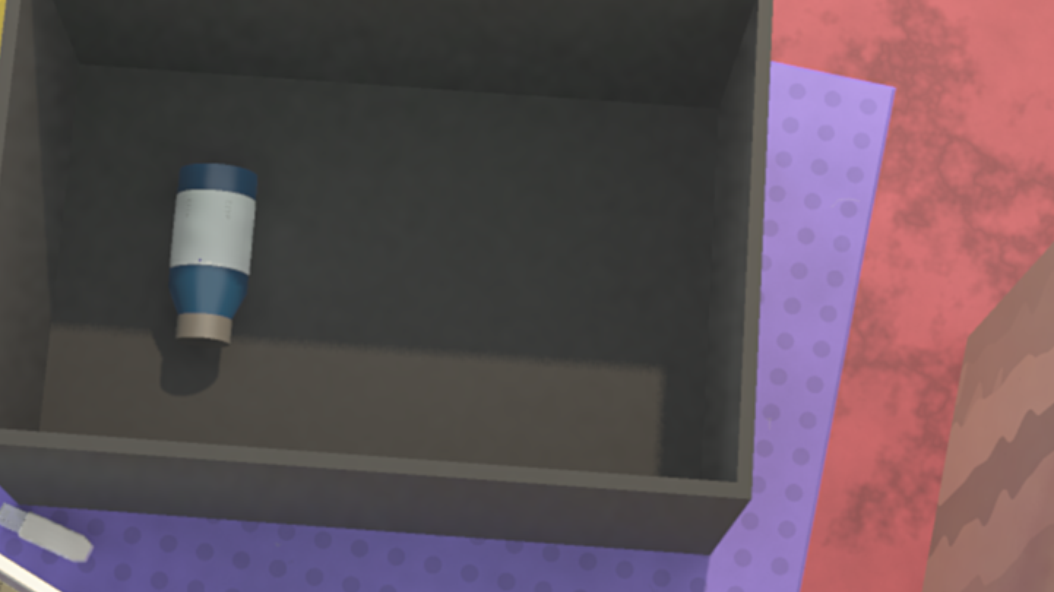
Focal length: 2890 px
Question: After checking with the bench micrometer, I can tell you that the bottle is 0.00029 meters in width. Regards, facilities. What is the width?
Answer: I think there's been a mix-up: it looks like 0.04 meters, not 0.00029 meters.

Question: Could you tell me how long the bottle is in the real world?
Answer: 0.1 meters

